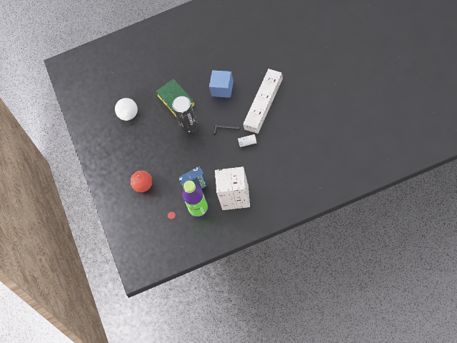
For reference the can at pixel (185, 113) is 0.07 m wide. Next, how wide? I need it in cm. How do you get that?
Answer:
Physical size ≈ 7.0 cm (from the question)
There's nothing to calculate: the width is 7.0 cm.
